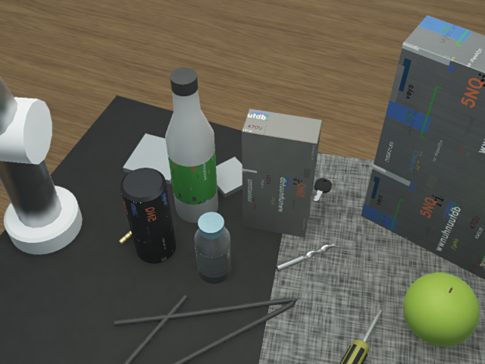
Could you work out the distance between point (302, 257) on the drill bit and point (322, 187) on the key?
12.7 centimeters
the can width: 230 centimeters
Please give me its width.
It looks closer to 5.1 centimeters, so I'd double-check that 230 centimeters.
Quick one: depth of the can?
67 centimeters
